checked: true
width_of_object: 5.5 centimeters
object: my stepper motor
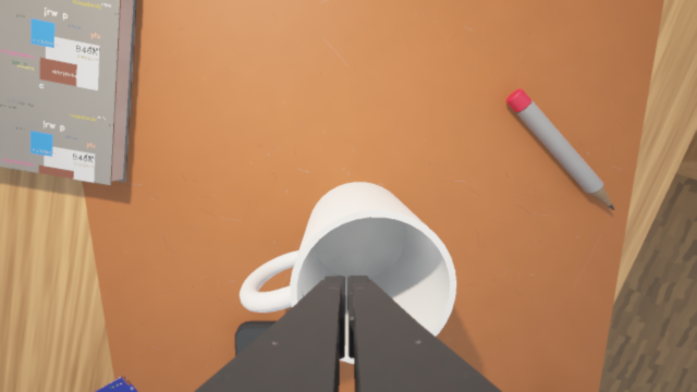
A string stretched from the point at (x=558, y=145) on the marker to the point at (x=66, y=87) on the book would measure 32.6 centimeters.
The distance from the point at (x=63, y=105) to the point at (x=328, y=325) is 23.3 centimeters.
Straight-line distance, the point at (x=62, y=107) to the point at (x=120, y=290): 13.4 centimeters.
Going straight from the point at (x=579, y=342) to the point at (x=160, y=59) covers 39.1 centimeters.
